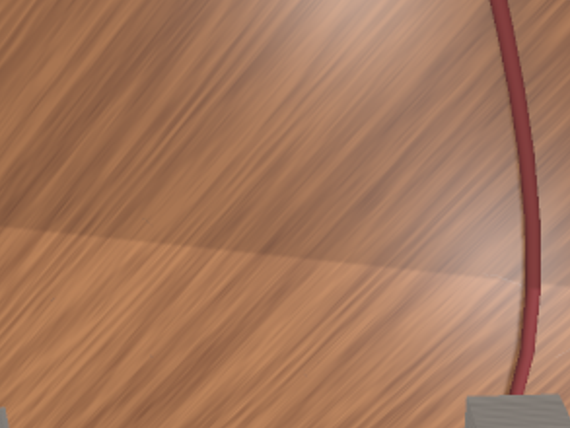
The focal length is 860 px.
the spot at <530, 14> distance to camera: 258 mm
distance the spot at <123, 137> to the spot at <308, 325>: 90 mm
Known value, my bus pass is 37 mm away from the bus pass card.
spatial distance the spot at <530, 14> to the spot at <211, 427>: 180 mm
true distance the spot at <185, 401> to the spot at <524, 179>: 143 mm
